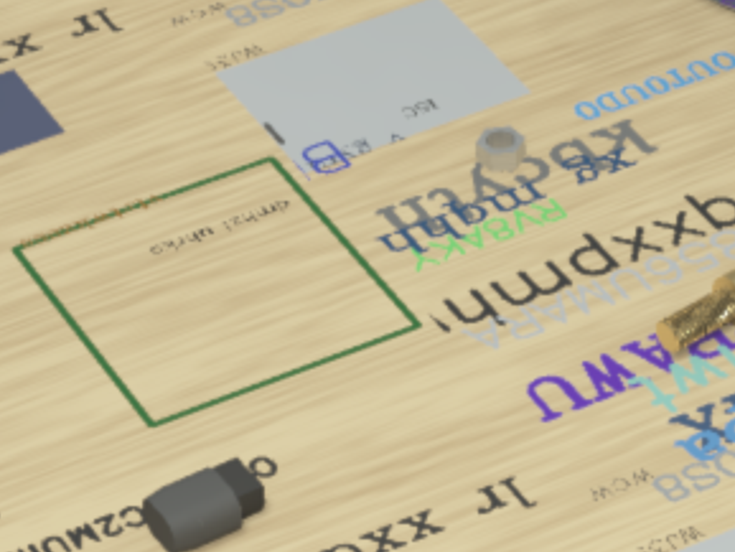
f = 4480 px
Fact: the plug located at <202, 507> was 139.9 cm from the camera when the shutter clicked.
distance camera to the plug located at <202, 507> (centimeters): 139.9
